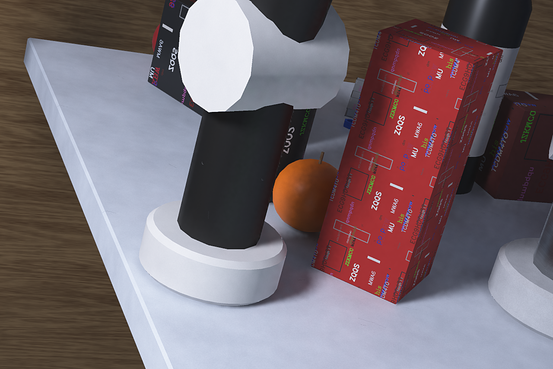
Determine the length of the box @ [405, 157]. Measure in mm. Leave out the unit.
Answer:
205
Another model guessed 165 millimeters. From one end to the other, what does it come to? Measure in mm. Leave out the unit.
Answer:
205
